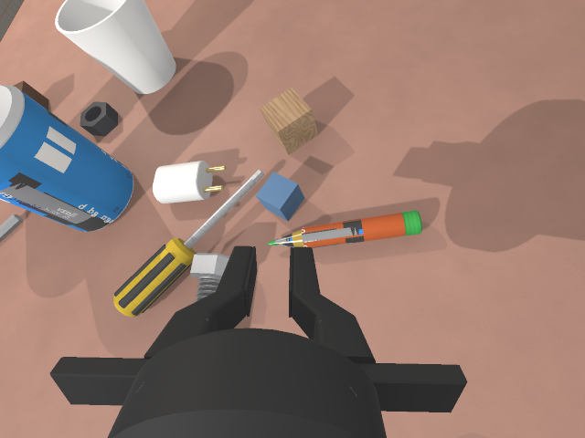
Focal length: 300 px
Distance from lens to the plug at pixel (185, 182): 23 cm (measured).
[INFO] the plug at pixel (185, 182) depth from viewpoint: 23 cm.
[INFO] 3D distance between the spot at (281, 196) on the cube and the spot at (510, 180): 14.6 cm.
